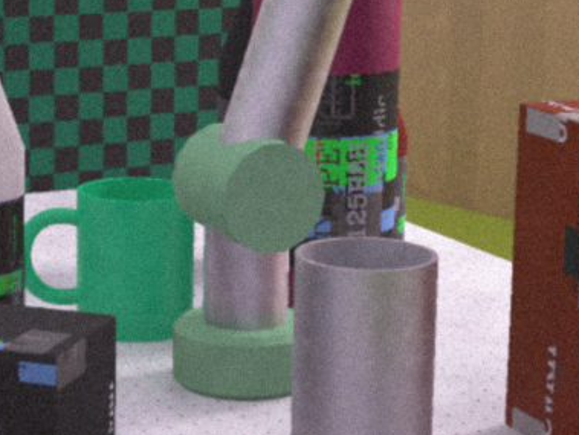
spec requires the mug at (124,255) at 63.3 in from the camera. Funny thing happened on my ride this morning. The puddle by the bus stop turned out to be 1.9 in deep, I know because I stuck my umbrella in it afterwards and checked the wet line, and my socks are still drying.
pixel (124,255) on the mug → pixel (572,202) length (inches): 11.8
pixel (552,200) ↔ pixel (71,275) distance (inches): 17
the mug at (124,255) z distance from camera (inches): 46
